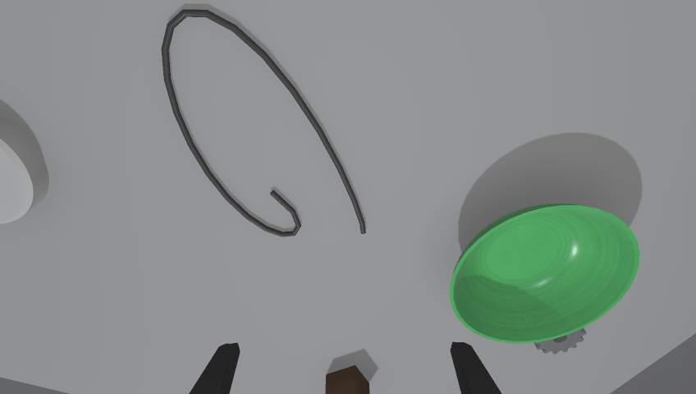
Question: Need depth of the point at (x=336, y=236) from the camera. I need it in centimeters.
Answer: Along the camera's viewing axis, the point at (x=336, y=236) is 31.6 cm out.

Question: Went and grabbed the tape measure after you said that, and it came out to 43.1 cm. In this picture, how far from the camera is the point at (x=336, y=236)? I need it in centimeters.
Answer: Measured from the camera, the point at (x=336, y=236) is 43.1 cm away.

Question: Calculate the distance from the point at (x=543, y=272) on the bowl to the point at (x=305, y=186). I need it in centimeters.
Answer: Going straight from the point at (x=543, y=272) on the bowl to the point at (x=305, y=186) covers 30.8 cm.

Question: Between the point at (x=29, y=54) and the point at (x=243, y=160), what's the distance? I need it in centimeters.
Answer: The straight-line distance between the point at (x=29, y=54) and the point at (x=243, y=160) is 20.1 cm.

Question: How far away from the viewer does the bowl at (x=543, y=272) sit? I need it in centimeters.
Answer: The distance from the camera to the bowl at (x=543, y=272) is 45.5 cm.

